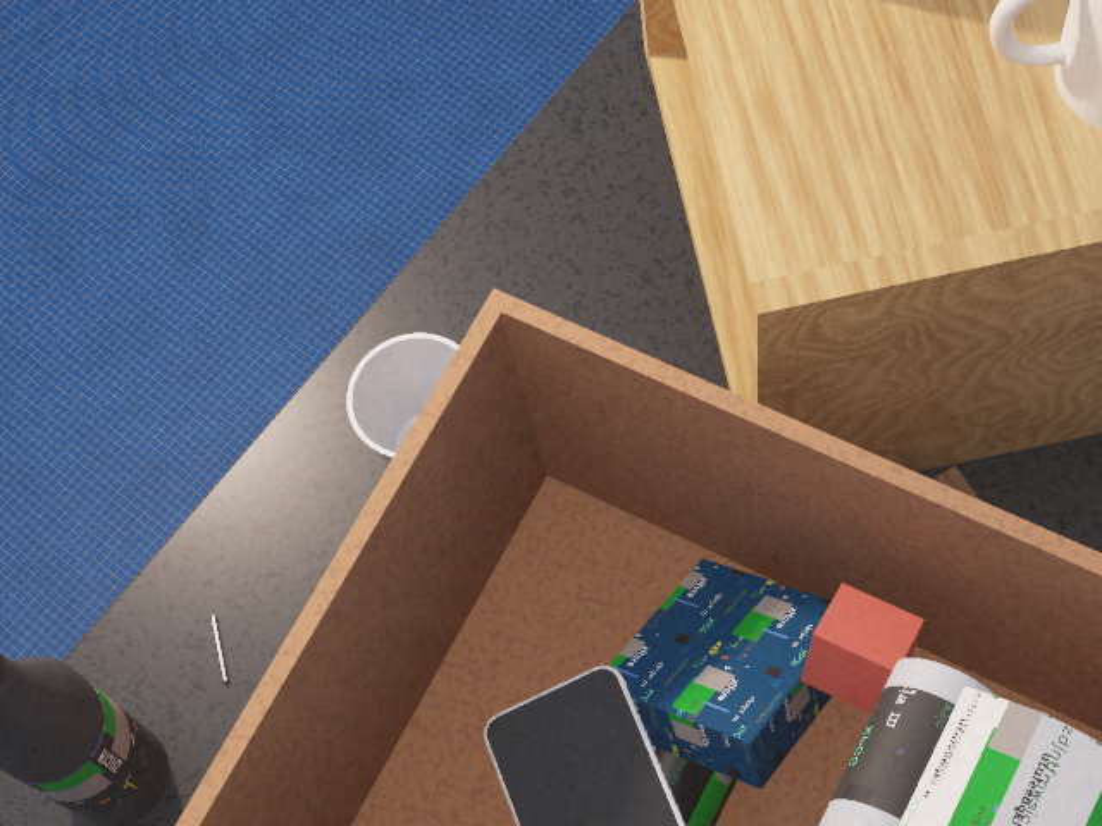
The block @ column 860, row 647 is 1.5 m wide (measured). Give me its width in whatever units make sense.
I think there's been a mix-up: it looks like 1.5 inches, not 1.5 m.
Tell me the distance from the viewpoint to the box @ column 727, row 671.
Approximately 36.6 inches
